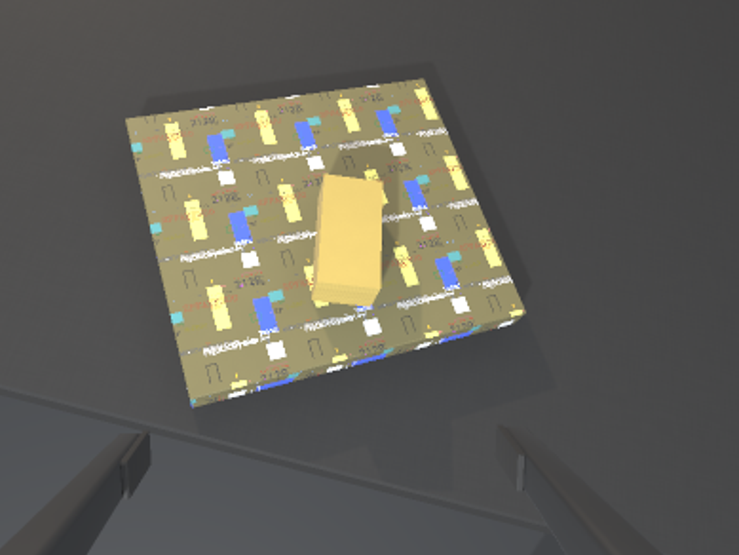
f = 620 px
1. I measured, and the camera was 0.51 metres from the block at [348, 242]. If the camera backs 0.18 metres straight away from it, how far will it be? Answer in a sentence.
Going by the figure you gave, it's 0.69 metres.
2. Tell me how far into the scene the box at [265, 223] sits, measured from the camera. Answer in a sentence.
Along the camera's viewing axis, the box at [265, 223] is 0.545 metres out.
